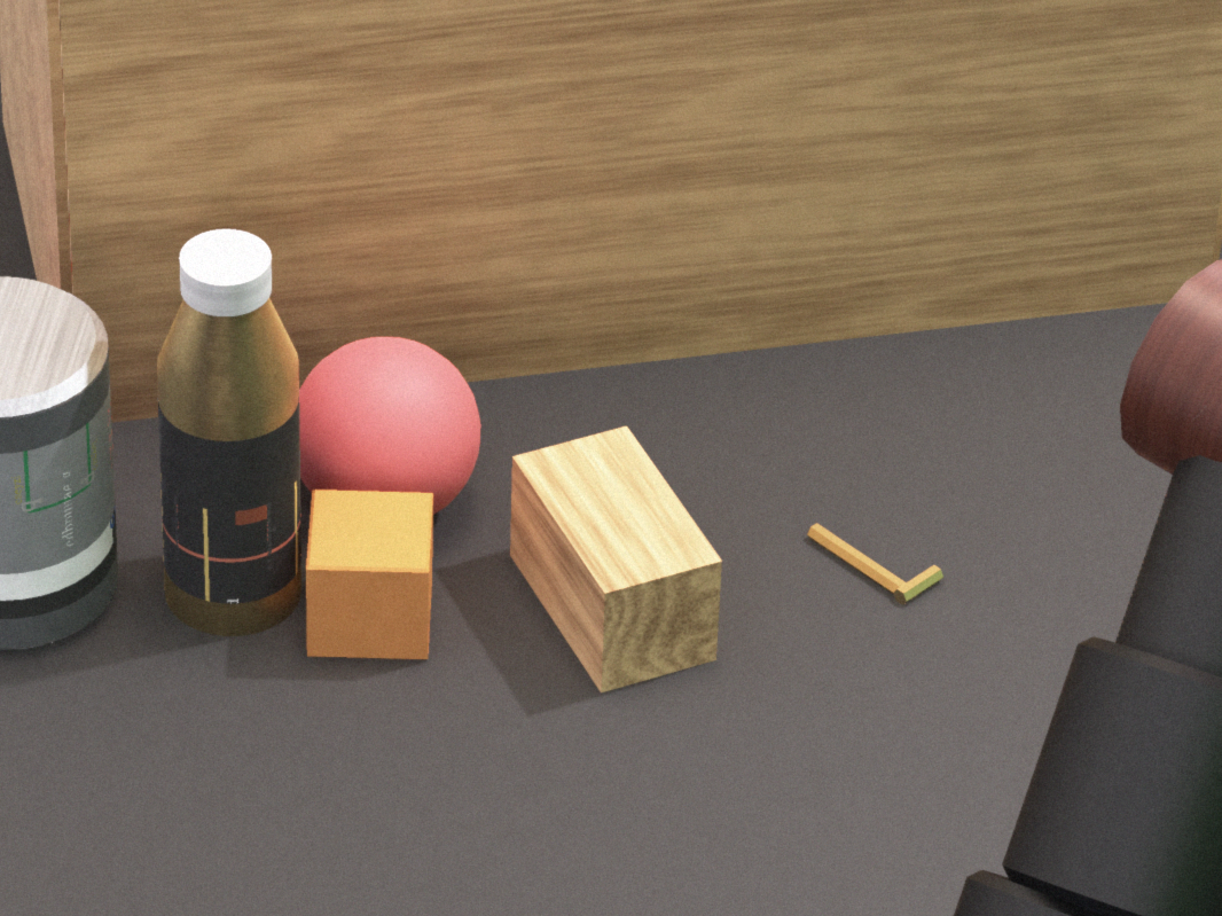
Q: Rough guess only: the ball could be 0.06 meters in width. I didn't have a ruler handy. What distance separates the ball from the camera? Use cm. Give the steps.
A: True size ~ 6.3 cm
Opposite edges: (299, 405), (480, 437)
Size in pixels = sqrt((480 - 299)**2 + (437 - 405)**2) = 184 px
Focal length ~ 5230 px
Depth = focal length * true size / size in pixels = 5230 * 6.3 / 184 = 179.1 cm
